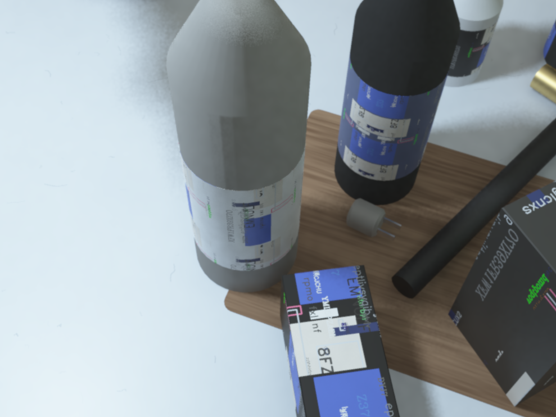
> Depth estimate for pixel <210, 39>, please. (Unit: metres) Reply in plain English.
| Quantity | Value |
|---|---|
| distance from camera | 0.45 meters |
It's 0.45 meters away.
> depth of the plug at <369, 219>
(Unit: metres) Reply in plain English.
The camera is 0.69 meters from the plug at <369, 219>.
